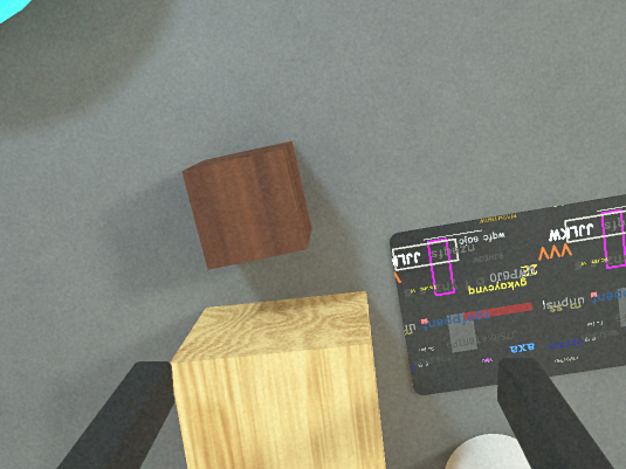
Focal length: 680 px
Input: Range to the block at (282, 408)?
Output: The block at (282, 408) sits about 6.8 inches away.
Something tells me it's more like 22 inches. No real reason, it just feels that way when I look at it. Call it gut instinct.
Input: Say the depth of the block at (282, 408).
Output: Depth: 6.8 inches.
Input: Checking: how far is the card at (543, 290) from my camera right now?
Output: Roughly 8.2 inches from the viewpoint.
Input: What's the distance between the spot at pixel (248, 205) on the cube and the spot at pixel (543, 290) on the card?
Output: Close to 3.8 inches.
